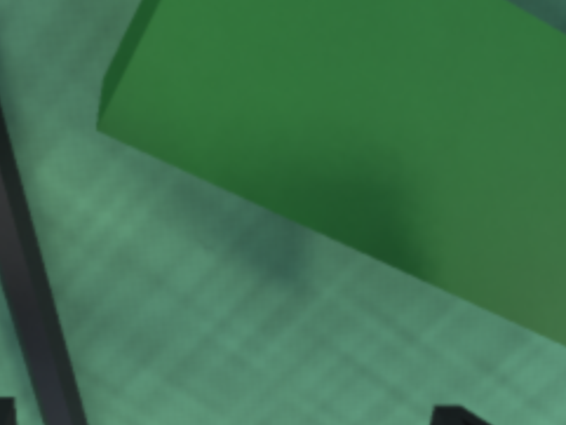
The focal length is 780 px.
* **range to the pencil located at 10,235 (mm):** 131
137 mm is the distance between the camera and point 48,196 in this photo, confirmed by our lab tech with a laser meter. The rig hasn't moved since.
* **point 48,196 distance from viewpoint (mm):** 137
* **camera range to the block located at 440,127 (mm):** 115
